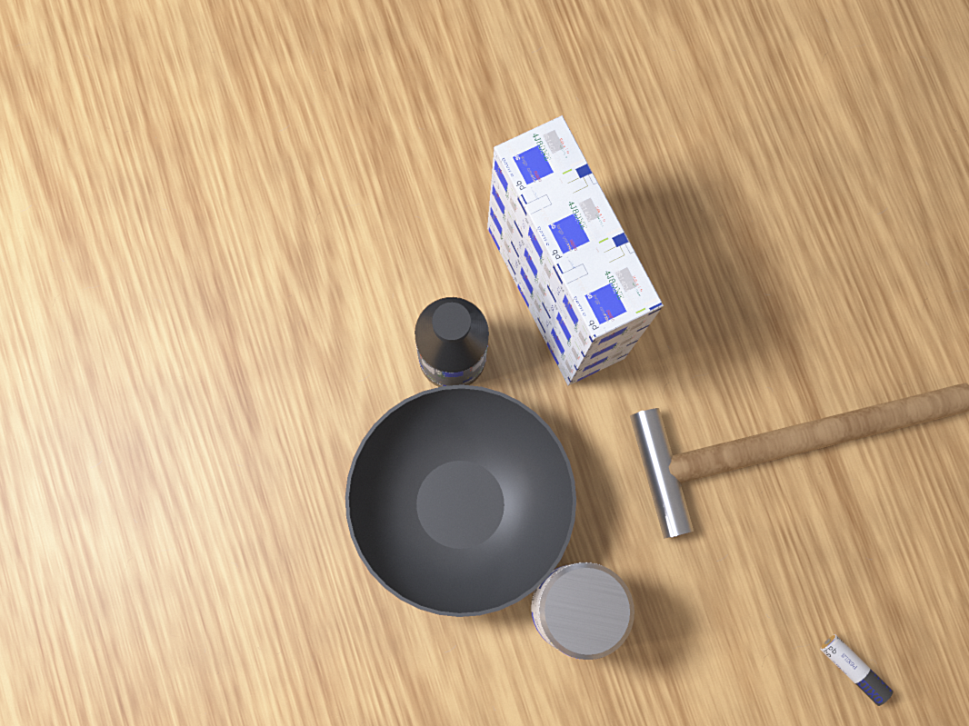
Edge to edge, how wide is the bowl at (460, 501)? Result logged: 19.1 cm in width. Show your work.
Real size = 19.1 cm (as stated)
There's nothing to calculate: the width is 19.1 cm.
